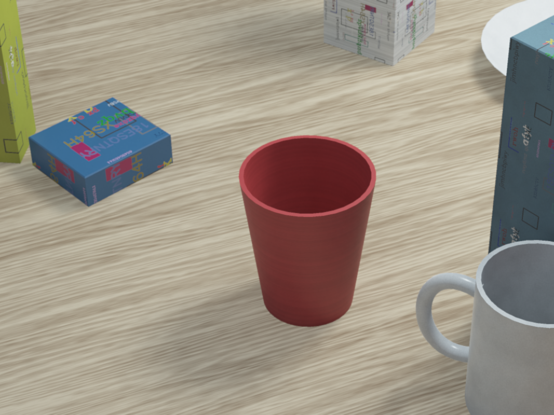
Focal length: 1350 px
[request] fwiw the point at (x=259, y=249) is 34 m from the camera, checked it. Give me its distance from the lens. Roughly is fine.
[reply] I think there's been a mix-up: it looks like 34 inches, not 34 m.
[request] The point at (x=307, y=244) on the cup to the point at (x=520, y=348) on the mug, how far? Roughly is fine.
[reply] 6 inches
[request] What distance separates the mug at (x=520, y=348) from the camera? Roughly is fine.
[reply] 30 inches
